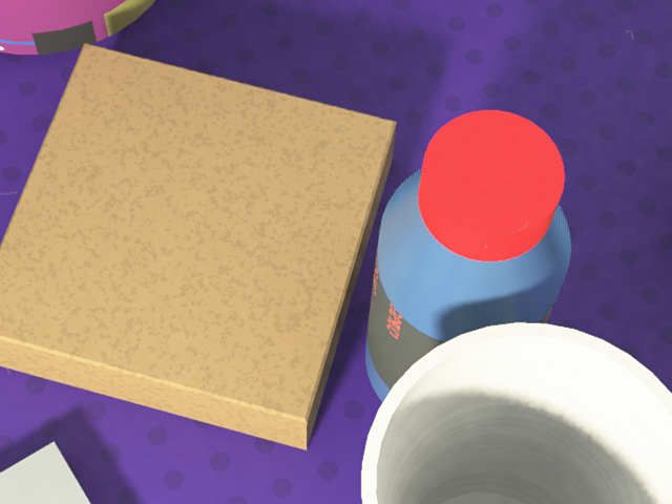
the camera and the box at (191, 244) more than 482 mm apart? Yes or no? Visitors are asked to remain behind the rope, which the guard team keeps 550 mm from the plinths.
no
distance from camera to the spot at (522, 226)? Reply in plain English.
It's 297 mm away.
